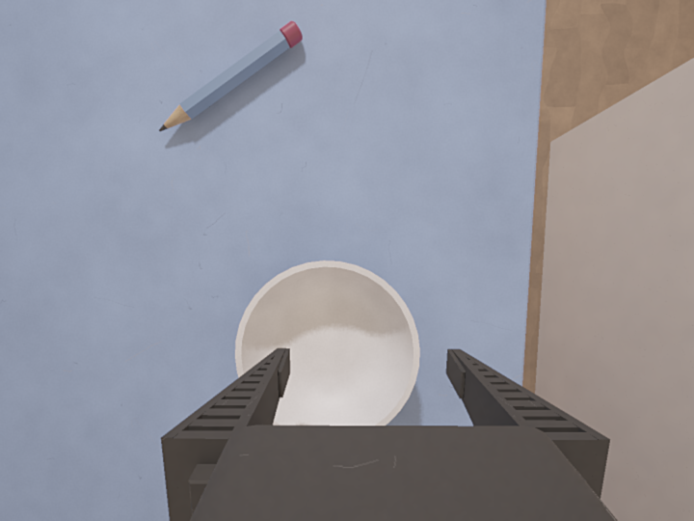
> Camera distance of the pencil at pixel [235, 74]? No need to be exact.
around 19 cm
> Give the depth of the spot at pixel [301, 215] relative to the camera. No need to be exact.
around 20 cm
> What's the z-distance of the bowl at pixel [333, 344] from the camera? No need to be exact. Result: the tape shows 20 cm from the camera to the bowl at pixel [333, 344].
20 cm
